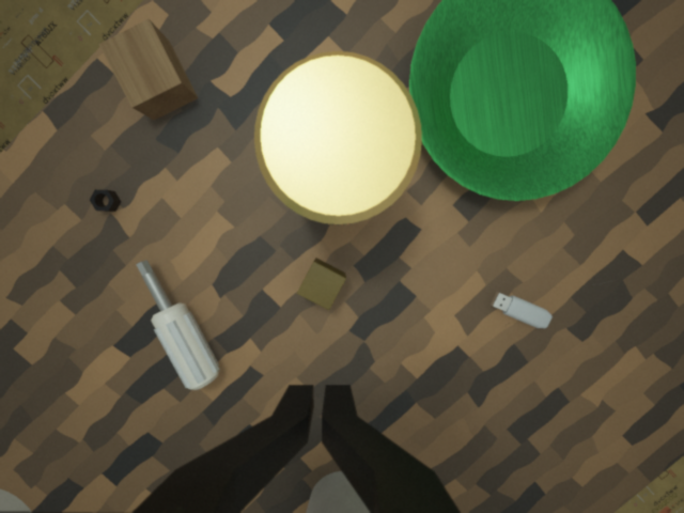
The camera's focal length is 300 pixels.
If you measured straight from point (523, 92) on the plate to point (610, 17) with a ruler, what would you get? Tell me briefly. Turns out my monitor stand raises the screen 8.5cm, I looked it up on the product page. Just about 6.8cm.
